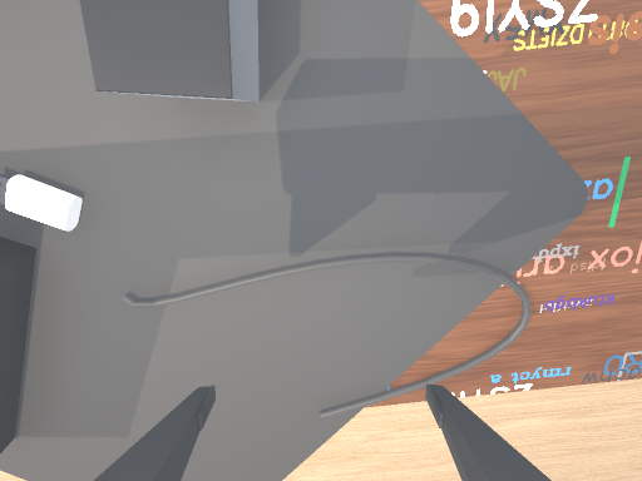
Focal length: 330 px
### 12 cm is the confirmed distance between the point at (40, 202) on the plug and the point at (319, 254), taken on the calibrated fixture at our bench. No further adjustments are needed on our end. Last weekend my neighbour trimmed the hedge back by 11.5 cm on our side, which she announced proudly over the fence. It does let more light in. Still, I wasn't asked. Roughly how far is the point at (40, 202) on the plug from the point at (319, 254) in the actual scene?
12 cm

